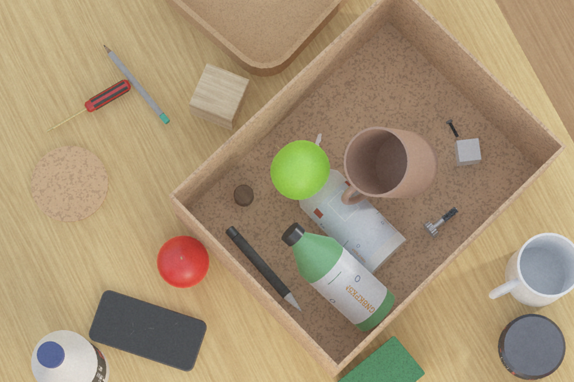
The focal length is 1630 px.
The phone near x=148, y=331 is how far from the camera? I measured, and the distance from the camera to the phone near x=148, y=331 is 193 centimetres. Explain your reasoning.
Depth ≈ 193.0 cm (given)
There's nothing to calculate: the depth is 193.0 cm.
